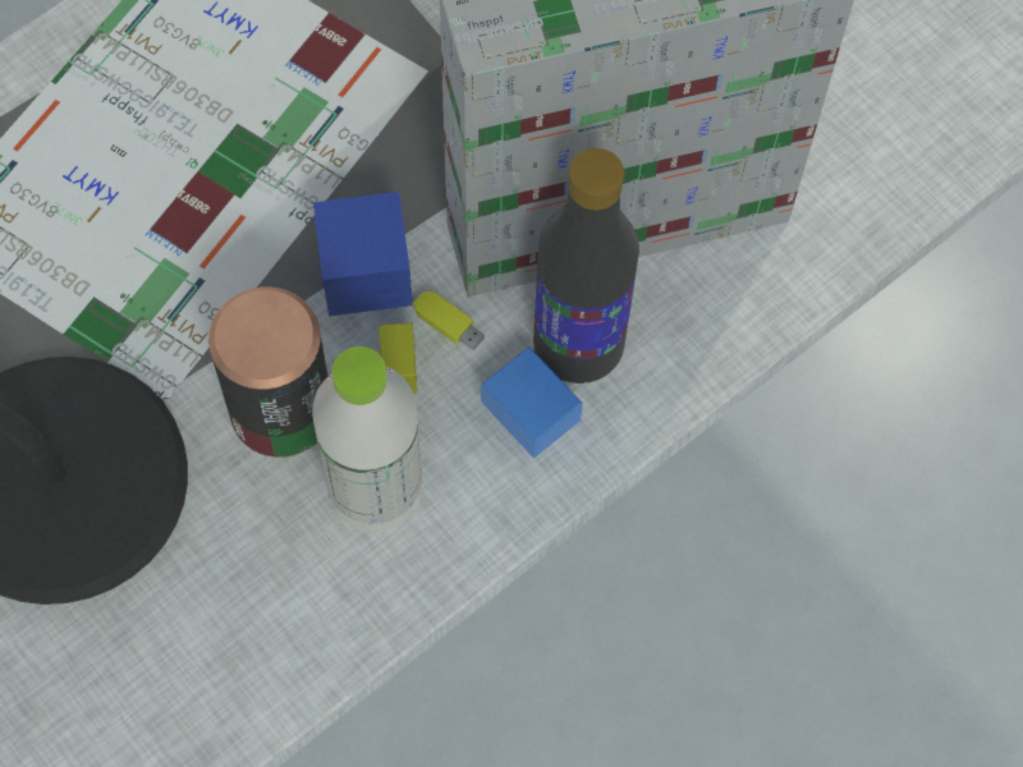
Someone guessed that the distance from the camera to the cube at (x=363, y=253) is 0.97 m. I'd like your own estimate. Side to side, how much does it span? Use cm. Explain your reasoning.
Depth ~ 132.9 cm
Edge pixels: (320, 259), (406, 248)
Apparent size = sqrt((406 - 320)**2 + (259 - 248)**2) = 87 px
Focal length ~ 2090 px
Actual size = depth * apparent size / focal length = 132.9 * 87 / 2090 = 5.5 cm
